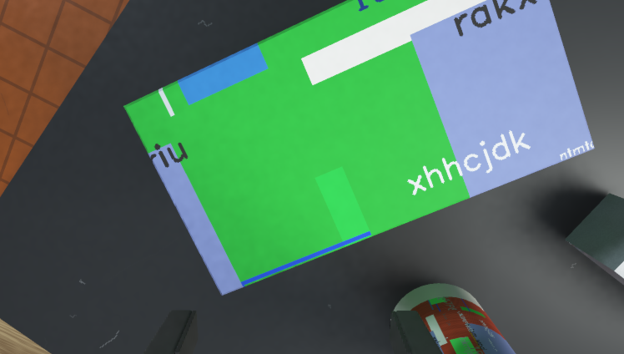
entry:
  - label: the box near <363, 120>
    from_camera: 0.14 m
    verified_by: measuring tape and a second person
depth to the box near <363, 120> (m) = 0.14
